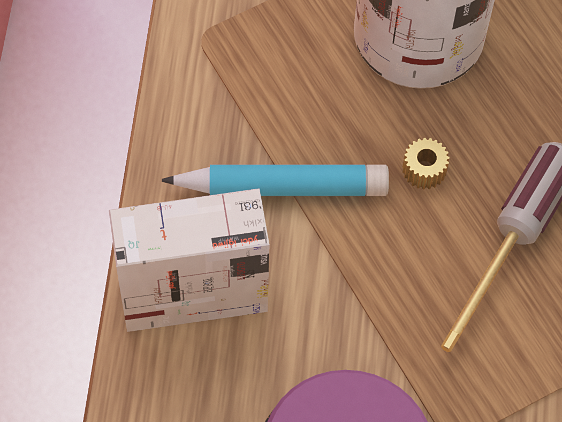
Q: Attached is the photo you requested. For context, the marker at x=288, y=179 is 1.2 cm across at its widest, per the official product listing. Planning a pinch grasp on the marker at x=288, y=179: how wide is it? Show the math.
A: True span ≈ 1.2 cm (as stated)
Answer: 1.2 cm
